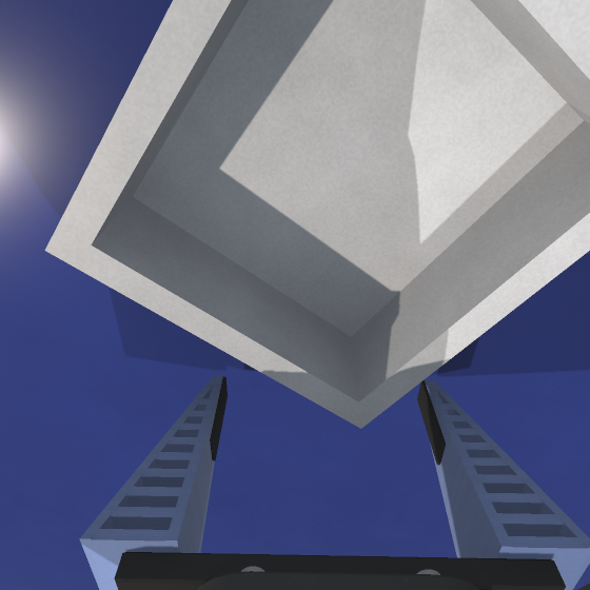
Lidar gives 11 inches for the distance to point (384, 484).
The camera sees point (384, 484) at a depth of 11 inches.
